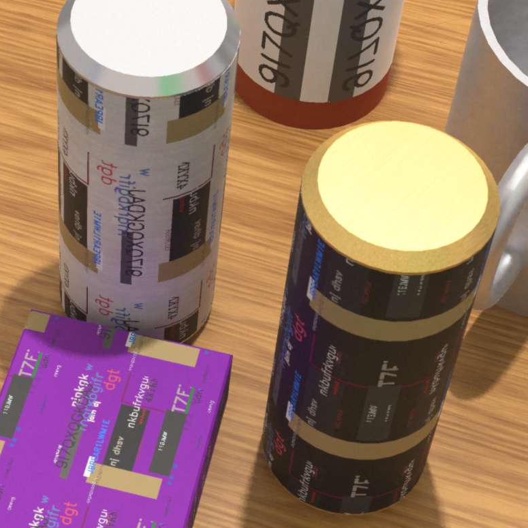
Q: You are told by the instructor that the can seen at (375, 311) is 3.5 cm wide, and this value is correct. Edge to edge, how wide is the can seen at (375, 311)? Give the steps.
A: True size ≈ 3.5 cm (from the question)
Answer: 3.5 cm
